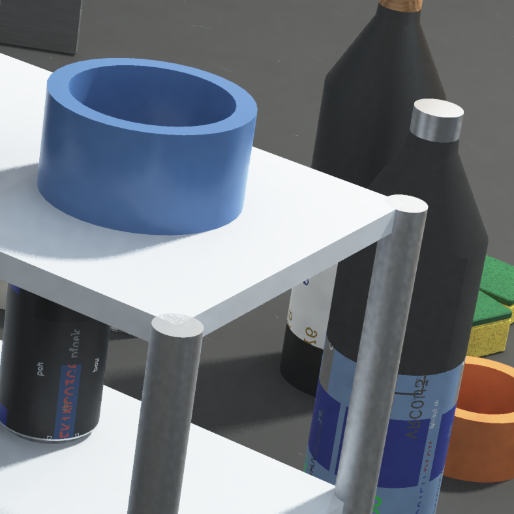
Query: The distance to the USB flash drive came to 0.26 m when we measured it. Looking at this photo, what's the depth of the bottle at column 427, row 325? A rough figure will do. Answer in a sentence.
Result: The z-distance from the camera to the bottle at column 427, row 325 is 1.23 m.
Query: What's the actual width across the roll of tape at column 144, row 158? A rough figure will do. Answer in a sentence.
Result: For the roll of tape at column 144, row 158, the width is 0.09 m.
